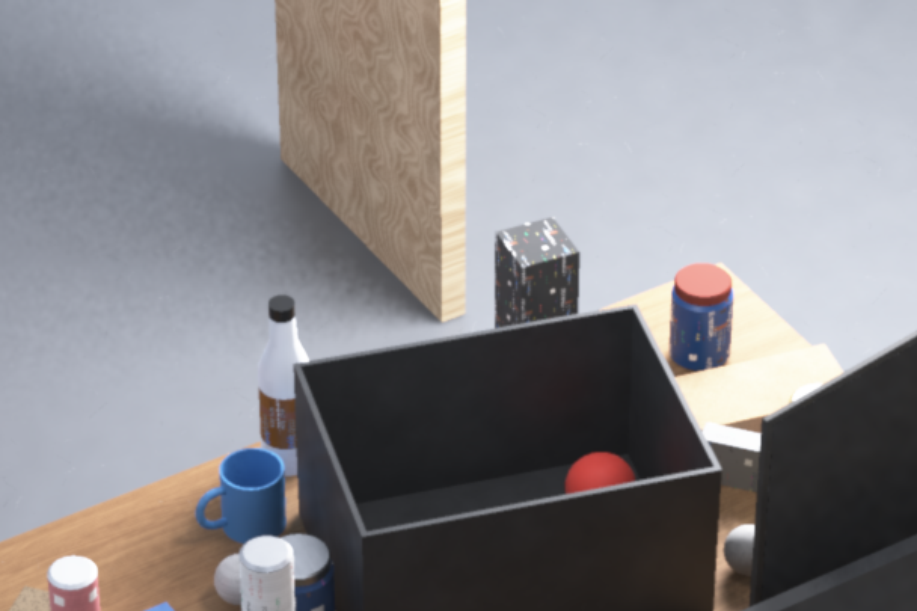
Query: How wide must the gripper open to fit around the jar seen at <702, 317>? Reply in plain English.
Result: Edge to edge, the jar seen at <702, 317> spans 0.07 m.
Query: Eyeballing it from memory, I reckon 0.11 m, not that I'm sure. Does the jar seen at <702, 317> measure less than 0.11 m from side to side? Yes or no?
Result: Yes
